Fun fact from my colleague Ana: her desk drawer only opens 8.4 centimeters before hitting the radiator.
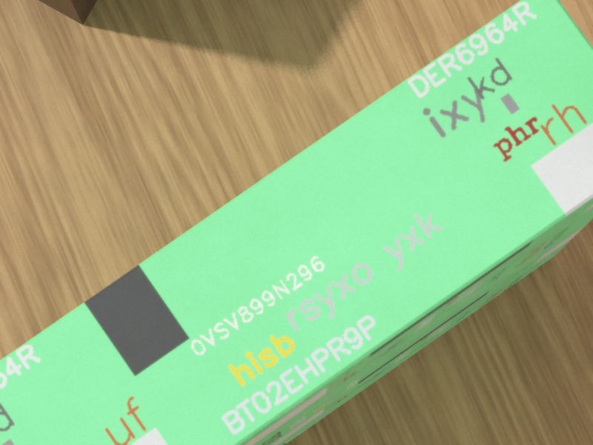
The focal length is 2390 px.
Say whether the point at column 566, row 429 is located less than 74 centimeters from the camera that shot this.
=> No.
